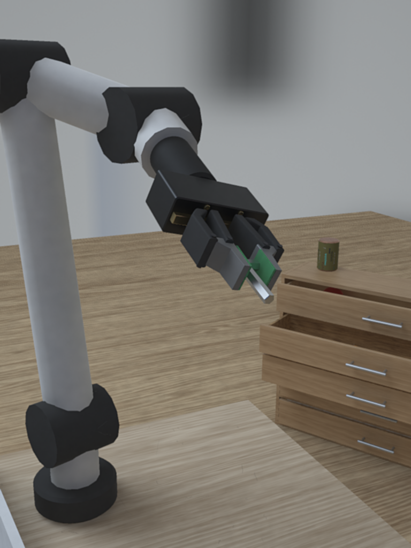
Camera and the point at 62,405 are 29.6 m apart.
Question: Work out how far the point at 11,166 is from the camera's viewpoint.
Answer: Approximately 28.2 in.

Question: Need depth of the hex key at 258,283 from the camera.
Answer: Maybe 19.1 in.

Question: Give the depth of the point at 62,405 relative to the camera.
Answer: About 29.6 in, going by the photo. Is 29.6 m a typo?

